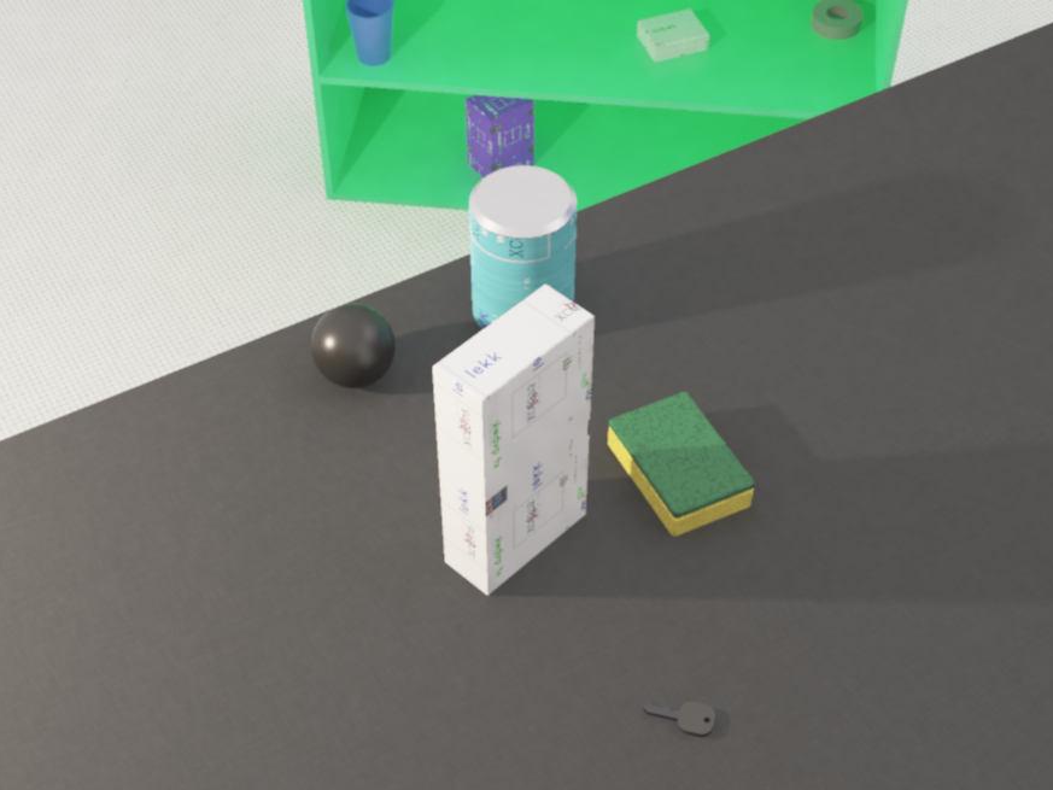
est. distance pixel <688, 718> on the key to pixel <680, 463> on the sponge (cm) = 18.6
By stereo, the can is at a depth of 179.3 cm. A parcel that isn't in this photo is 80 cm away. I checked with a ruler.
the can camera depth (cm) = 179.3
